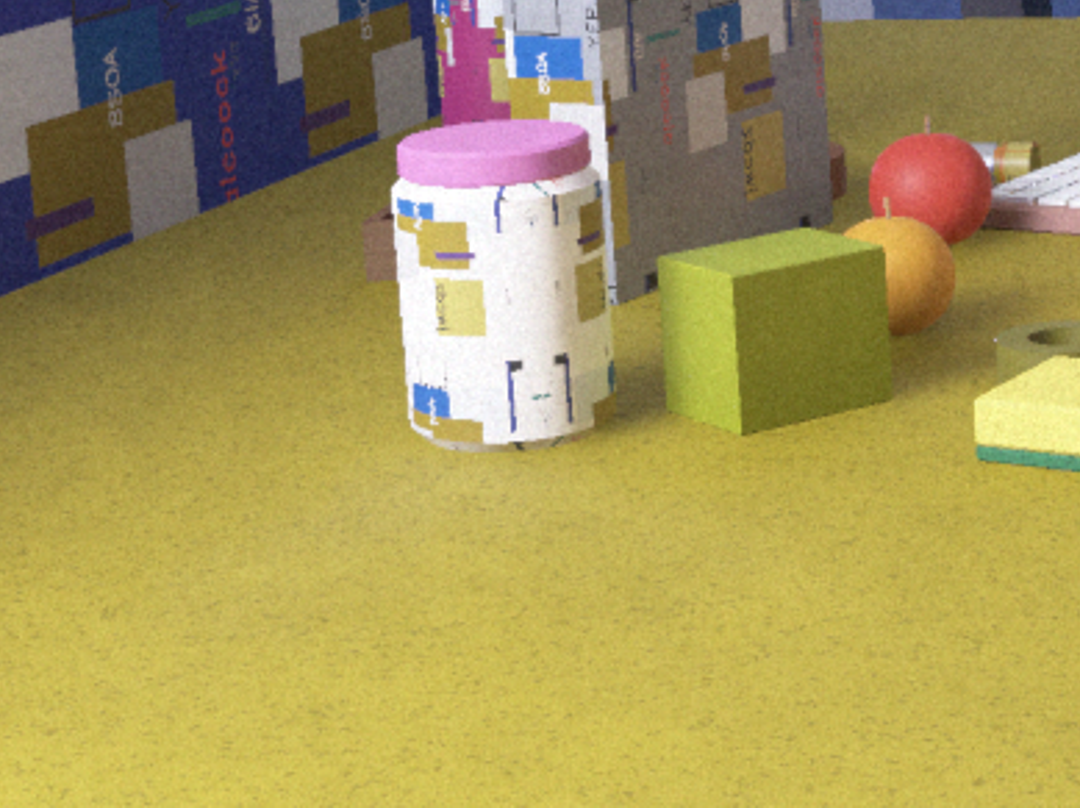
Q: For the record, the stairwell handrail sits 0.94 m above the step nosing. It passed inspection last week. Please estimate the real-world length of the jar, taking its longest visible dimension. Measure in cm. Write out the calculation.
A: Depth ≈ 129.7 cm
Edge pixels: (492, 123), (514, 450)
Apparent span = sqrt((514 - 492)^2 + (450 - 123)^2) = 328 px
Focal length ≈ 3100 px
Actual span = depth * apparent span / focal length = 129.7 * 328 / 3100 = 13.7 cm
